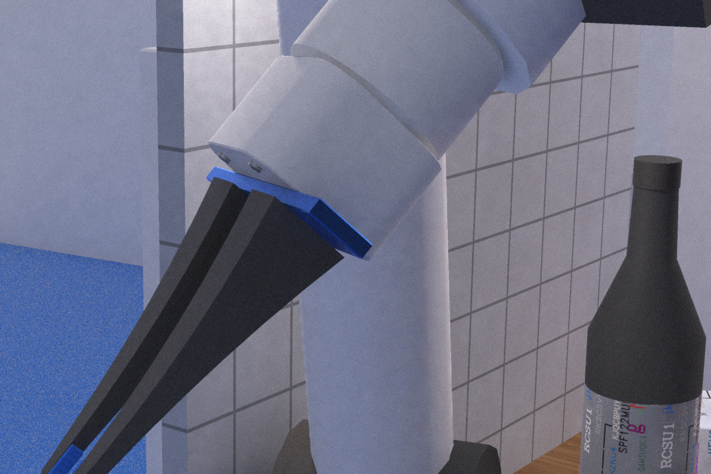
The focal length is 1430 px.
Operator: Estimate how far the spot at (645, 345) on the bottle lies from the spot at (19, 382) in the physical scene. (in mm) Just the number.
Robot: 3393
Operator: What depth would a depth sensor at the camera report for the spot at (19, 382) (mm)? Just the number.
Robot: 4073
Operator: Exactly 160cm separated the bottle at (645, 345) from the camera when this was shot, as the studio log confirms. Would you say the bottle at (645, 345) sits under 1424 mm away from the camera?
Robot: no
